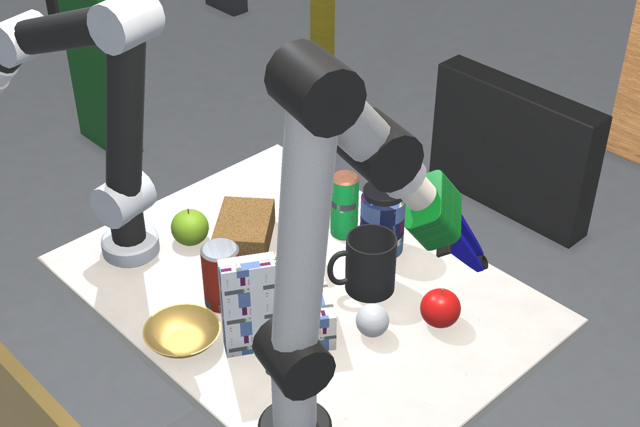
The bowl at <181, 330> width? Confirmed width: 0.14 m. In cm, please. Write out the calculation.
True size = 14.0 cm (from the question)
So the width is 14.0 cm.
